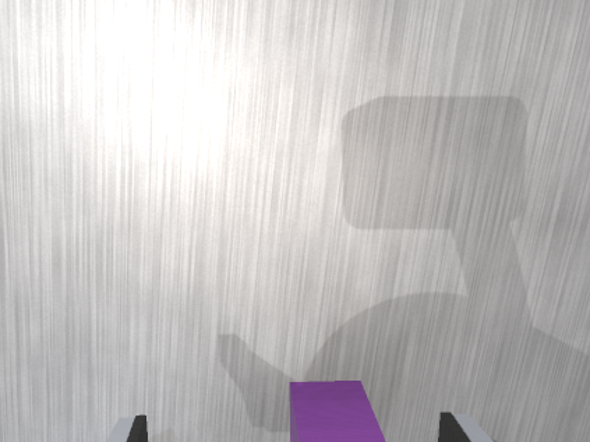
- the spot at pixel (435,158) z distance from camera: 18 centimeters
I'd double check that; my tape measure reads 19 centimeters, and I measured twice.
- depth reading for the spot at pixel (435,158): 19 centimeters
